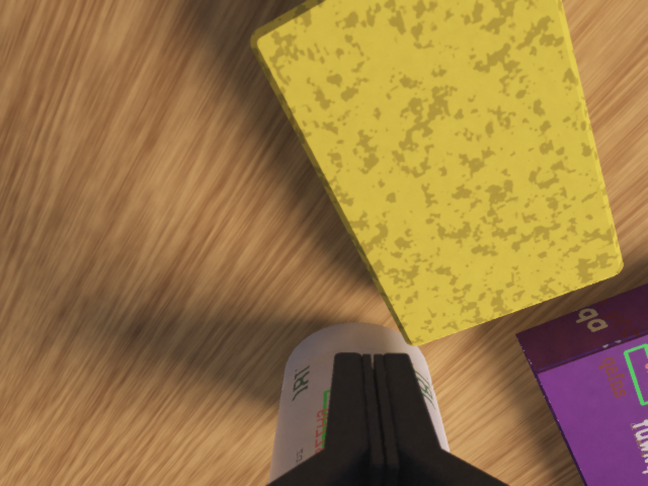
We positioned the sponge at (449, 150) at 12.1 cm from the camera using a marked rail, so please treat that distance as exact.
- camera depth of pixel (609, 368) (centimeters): 16.2
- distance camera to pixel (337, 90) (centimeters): 11.5
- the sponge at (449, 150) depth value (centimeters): 12.1
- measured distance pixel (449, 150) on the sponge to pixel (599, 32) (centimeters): 6.1
